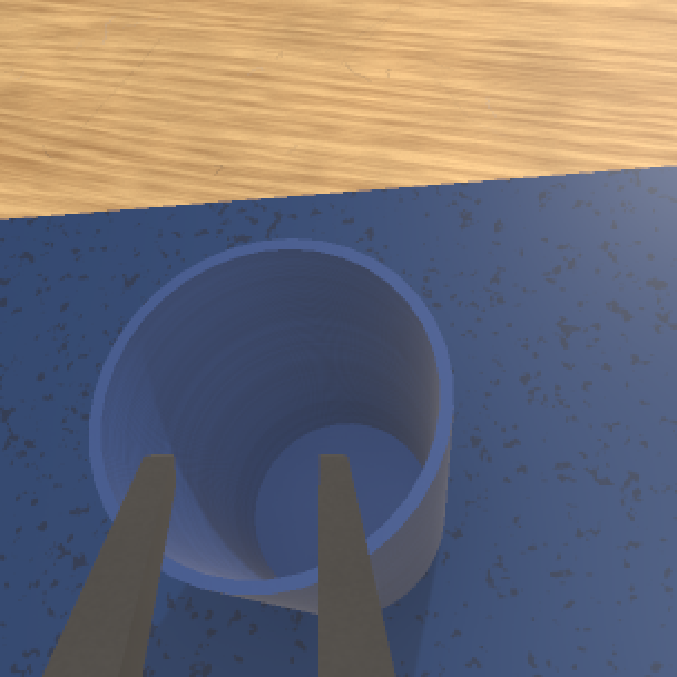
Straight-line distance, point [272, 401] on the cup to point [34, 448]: 93 millimeters.
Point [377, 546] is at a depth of 212 millimeters.
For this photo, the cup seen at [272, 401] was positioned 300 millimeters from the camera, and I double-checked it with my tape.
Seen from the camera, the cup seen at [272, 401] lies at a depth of 300 millimeters.
